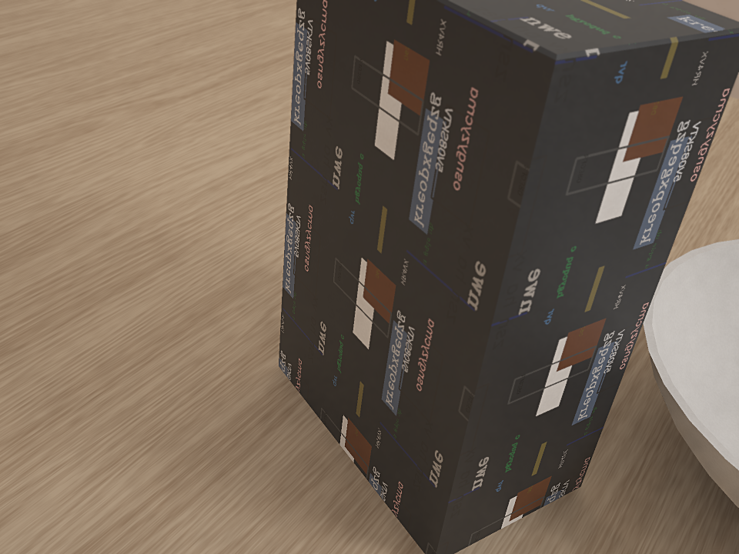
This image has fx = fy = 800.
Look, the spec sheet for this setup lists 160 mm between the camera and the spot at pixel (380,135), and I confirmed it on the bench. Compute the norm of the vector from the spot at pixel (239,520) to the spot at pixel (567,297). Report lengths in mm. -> It comes to 95 mm.
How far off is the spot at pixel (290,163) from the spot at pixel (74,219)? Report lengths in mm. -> Straight line: 128 mm.
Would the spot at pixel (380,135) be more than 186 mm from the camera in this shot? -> no
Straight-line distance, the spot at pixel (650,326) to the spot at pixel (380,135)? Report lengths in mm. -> It comes to 96 mm.
